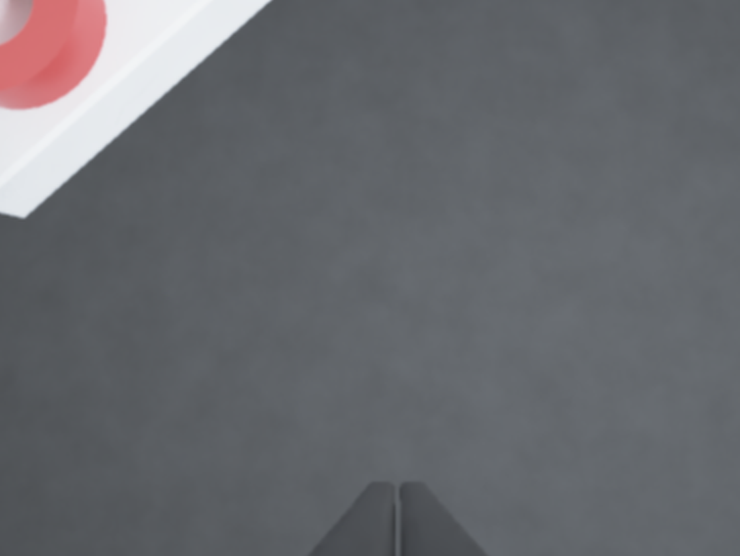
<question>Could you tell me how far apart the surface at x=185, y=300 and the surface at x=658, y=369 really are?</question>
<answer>It's about 64.2cm.</answer>
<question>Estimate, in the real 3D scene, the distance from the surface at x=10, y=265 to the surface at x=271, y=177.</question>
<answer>approx 40cm</answer>
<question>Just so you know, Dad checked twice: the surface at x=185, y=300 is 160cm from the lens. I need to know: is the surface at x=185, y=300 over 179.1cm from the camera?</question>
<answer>no</answer>
